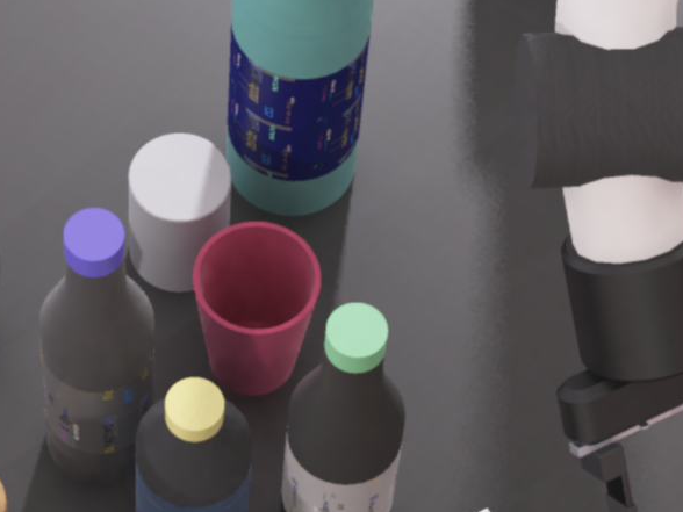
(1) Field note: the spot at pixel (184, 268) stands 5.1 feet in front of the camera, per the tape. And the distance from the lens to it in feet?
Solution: 5.1 feet
